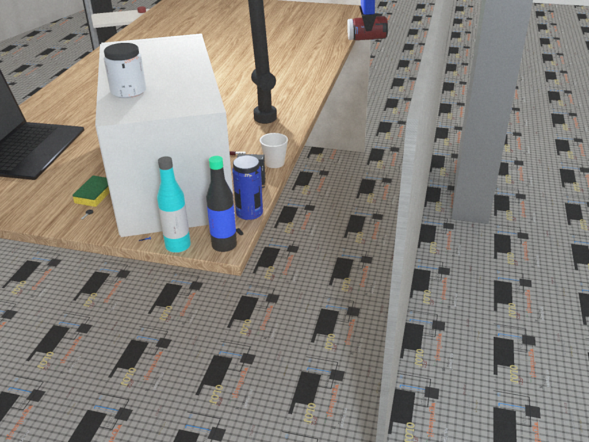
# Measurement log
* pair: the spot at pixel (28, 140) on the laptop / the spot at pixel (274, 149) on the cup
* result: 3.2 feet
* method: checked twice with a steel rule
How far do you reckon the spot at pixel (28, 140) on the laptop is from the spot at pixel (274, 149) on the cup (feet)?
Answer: 3.2
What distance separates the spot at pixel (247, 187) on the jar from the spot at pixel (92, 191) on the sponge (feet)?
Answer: 1.8
